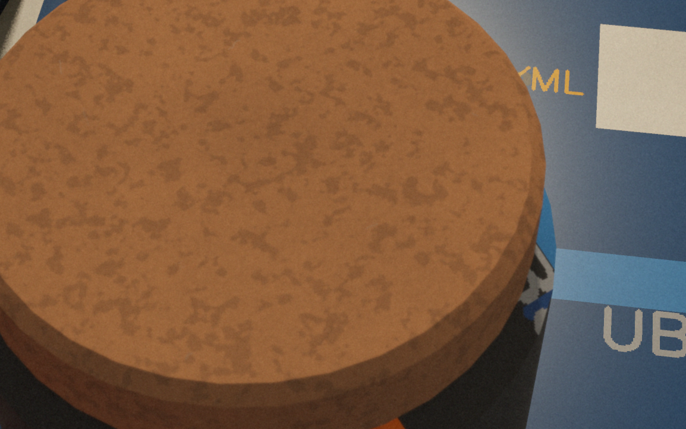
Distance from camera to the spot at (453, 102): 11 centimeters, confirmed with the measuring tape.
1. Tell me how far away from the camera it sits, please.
Relative to the camera, the spot at (453, 102) sits at a depth of 11 centimeters.
